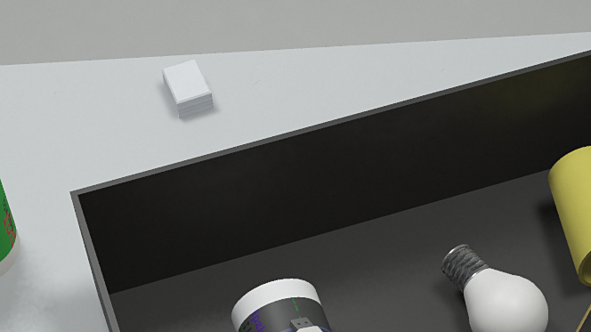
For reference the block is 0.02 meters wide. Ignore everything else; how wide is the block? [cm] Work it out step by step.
Actual size = 2.0 cm, as given
There's nothing to calculate: the width is 2.0 cm.
